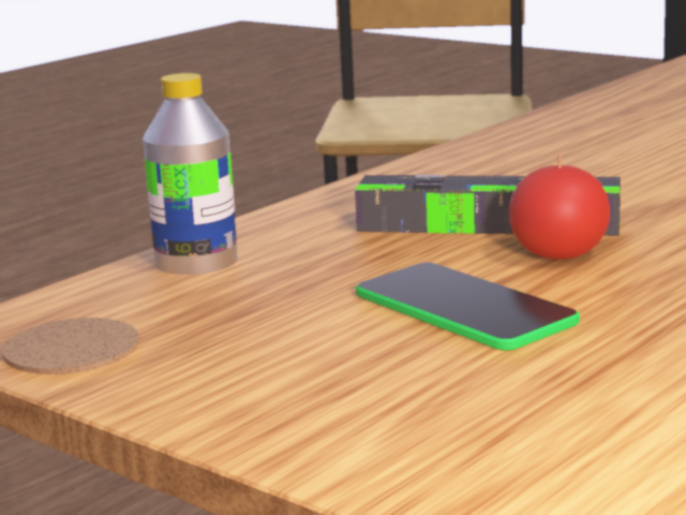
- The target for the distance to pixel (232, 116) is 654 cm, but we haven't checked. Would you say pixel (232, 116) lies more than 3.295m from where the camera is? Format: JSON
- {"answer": true}
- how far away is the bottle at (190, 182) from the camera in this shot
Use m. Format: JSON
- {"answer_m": 1.055}
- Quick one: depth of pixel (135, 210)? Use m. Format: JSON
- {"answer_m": 4.017}
